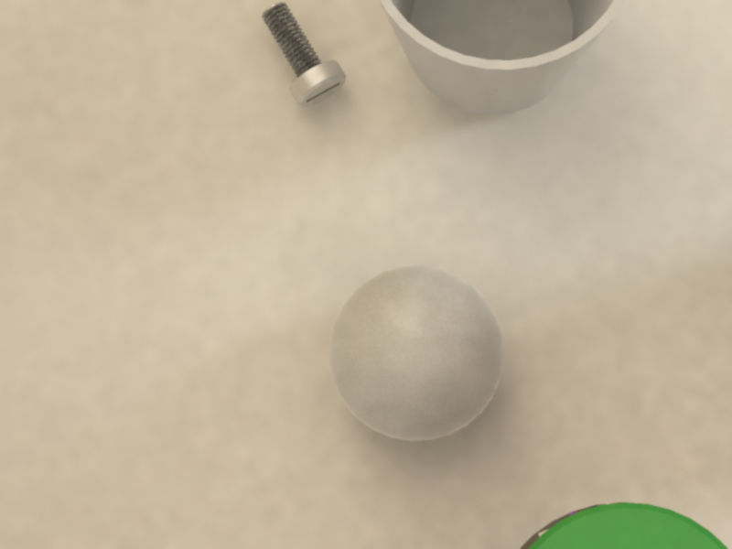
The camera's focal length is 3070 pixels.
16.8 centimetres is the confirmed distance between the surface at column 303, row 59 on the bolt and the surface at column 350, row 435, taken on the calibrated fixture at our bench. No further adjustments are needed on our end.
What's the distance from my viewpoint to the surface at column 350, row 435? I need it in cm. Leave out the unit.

132.7

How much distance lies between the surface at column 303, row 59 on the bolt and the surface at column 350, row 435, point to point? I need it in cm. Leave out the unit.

16.8

